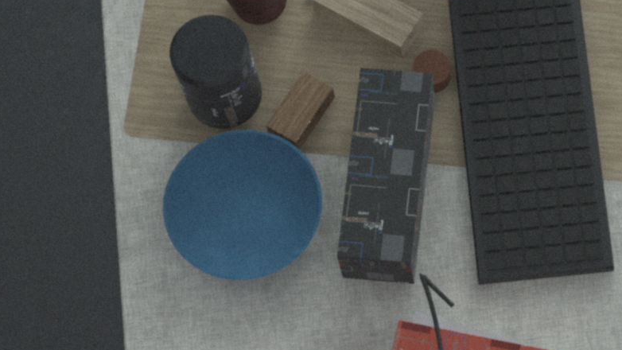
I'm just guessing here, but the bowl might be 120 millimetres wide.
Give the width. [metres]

0.15 metres, roughly.

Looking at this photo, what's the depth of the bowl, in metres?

Estimated at 1.87 metres.

